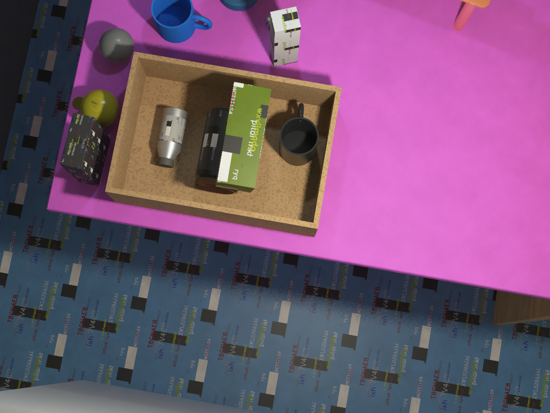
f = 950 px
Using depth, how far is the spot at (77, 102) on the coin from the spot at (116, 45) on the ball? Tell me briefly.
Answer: Roughly 0.14 m.
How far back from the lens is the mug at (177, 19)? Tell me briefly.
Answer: Roughly 1.84 m from the viewpoint.
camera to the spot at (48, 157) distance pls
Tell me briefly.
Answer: Somewhere near 2.59 m.
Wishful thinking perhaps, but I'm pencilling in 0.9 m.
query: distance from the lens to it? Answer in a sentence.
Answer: The spot at (48, 157) sits about 2.59 m away.
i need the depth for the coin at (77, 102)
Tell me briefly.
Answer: Somewhere near 1.81 m.
